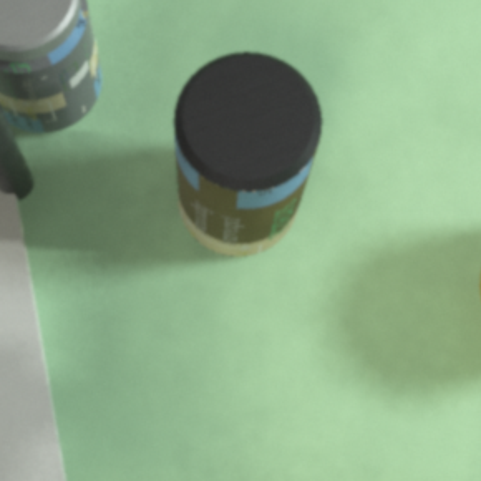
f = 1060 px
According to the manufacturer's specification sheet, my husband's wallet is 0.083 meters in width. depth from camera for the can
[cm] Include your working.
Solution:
Physical size ≈ 6.1 cm
Edges: (176, 154), (315, 154)
Size in pixels = 315 − 176 = 139 px
Depth = focal length × physical size ÷ size in pixels = 1060 × 6.1 ÷ 139 = 46.5 cm
